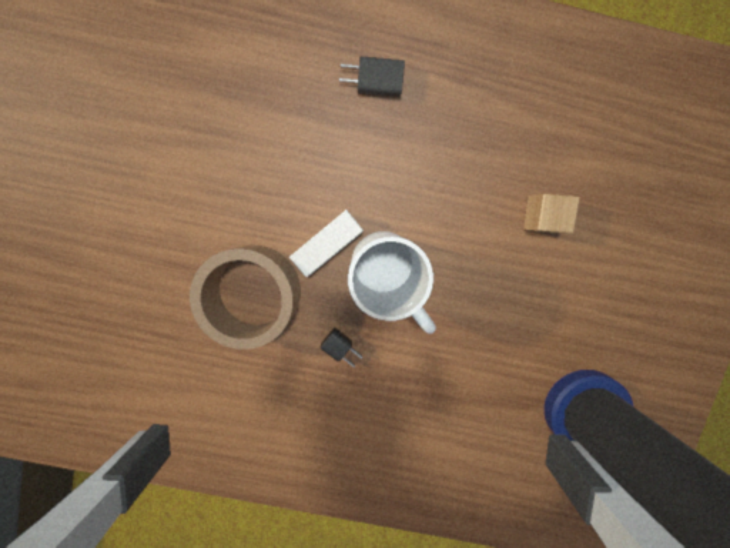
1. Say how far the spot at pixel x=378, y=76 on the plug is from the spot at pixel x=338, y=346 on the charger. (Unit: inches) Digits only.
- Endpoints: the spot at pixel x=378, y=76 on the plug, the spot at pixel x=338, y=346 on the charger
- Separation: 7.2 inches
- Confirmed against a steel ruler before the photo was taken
7.2
